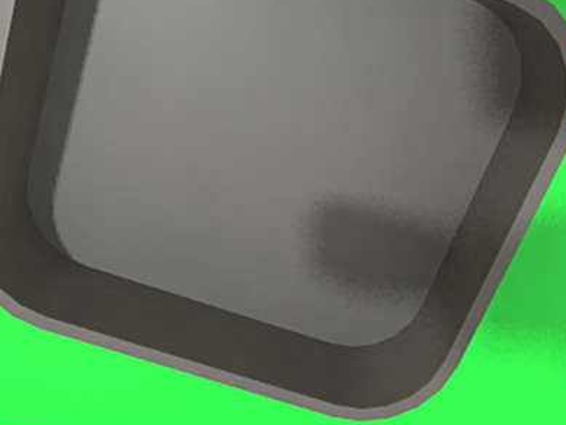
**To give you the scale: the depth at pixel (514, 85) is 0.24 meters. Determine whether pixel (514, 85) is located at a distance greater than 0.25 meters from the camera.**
No.

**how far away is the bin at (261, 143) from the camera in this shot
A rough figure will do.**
Approx. 0.25 meters.

